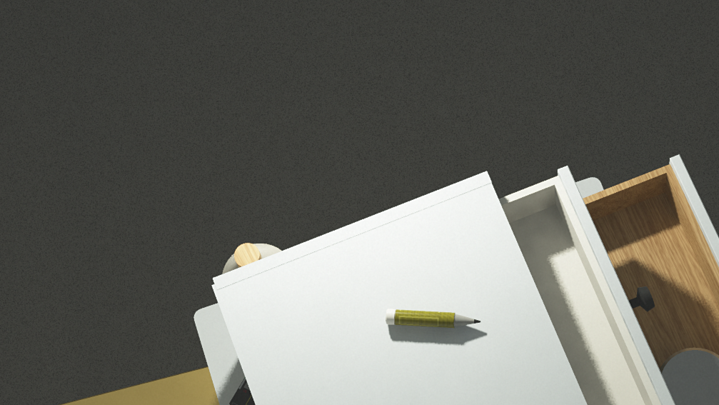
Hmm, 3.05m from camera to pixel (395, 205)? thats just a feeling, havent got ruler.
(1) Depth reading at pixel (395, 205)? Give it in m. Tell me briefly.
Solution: Around 3.46m.
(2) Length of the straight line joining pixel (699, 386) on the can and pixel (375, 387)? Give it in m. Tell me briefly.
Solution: 0.37m or so.
